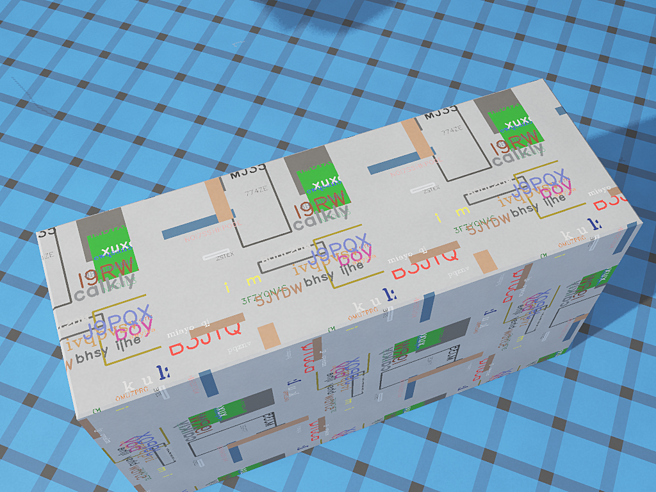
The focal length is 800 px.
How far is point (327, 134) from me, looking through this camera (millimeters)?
365
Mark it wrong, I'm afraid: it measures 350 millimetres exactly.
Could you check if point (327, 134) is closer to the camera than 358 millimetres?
Yes.
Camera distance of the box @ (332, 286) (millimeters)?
209
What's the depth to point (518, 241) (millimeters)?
215
